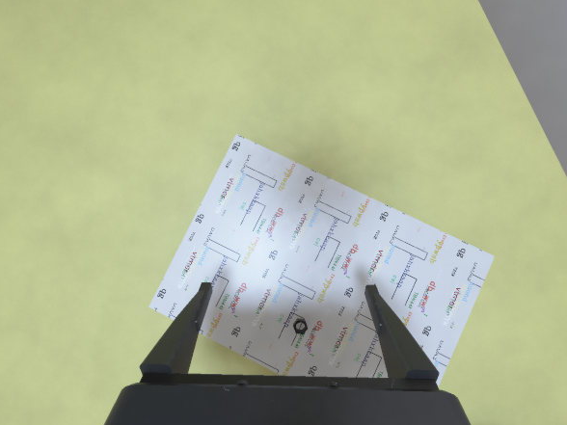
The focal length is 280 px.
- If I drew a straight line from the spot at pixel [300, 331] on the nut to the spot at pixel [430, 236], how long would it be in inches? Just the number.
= 4.8
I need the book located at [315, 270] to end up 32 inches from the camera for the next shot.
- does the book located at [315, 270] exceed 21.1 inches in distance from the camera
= No.
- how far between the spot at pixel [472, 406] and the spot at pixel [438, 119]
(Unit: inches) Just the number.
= 9.2
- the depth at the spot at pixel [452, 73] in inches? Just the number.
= 9.6
